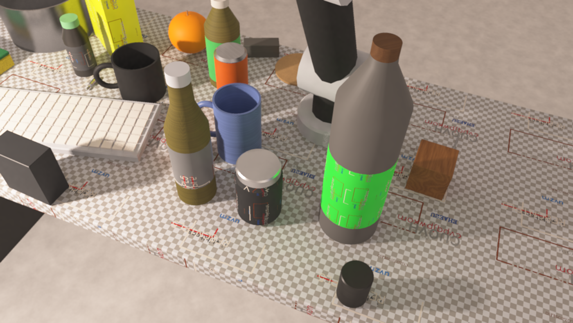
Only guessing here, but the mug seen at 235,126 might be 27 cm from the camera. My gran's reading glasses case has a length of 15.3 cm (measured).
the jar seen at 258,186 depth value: 63.2 cm
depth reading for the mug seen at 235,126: 71.4 cm
